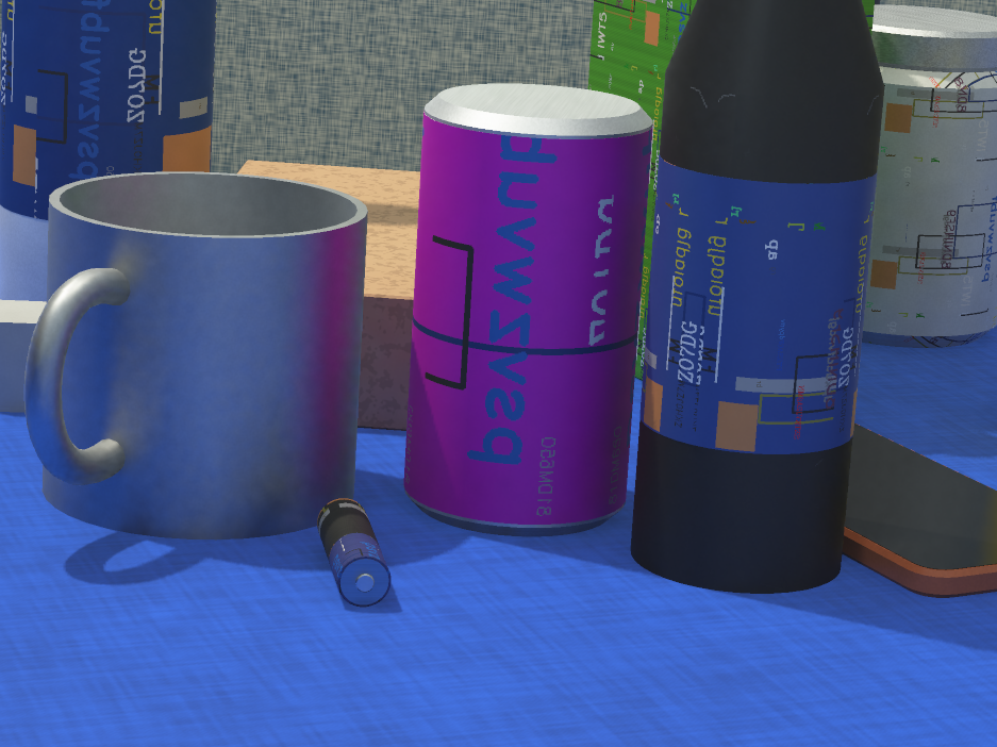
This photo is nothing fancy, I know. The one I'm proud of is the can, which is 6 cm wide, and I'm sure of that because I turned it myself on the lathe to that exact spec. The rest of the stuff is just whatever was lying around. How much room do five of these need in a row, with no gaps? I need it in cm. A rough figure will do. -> 30 cm
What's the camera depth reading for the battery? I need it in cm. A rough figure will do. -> 70 cm
